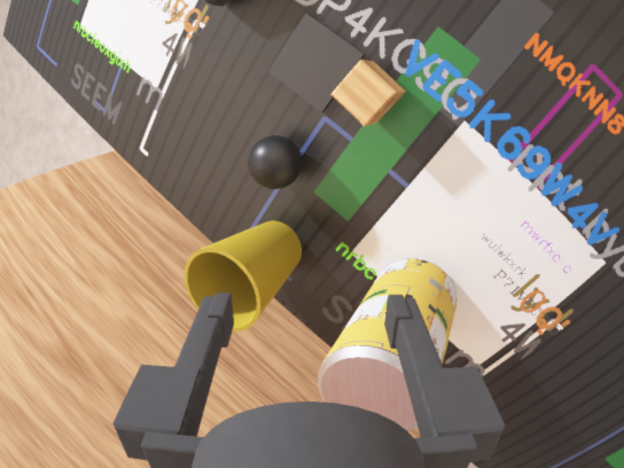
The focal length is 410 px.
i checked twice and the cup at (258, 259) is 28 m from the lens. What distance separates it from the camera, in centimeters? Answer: About 28 cm, going by the photo. Is 28 m a typo?
